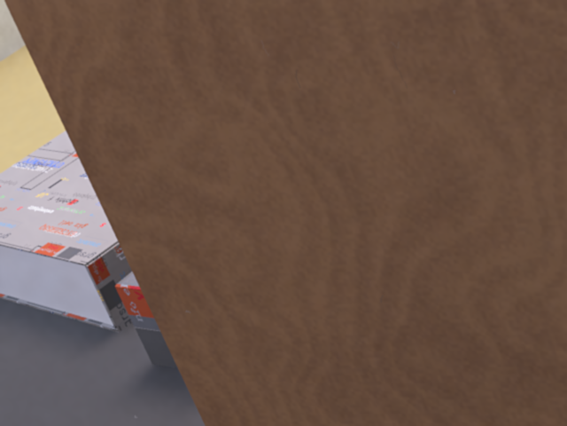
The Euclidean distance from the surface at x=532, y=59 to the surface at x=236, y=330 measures 11.5 cm.
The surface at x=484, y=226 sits 34.8 cm from the camera.
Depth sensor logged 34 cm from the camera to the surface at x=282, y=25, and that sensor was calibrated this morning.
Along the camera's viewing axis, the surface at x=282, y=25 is 34 cm out.
